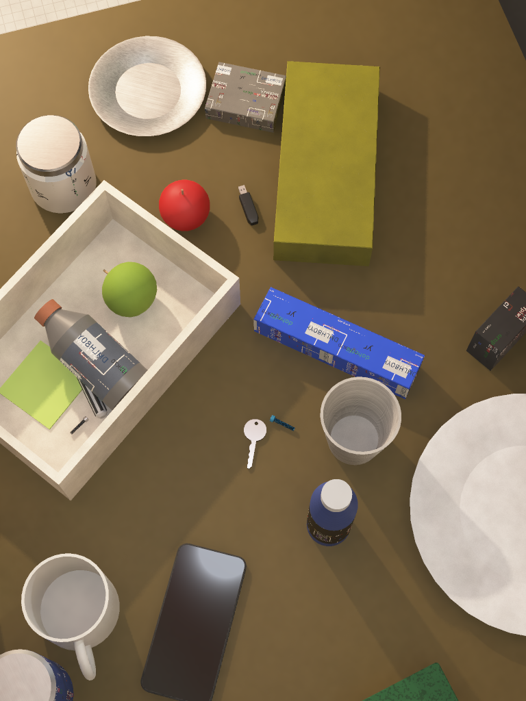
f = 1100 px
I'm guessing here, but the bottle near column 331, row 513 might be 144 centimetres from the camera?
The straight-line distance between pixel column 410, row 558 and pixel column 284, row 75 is 61 centimetres.
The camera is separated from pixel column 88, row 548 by 120 centimetres.
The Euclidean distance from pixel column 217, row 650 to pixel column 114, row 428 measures 26 centimetres.
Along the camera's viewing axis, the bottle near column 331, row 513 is 108 centimetres out.
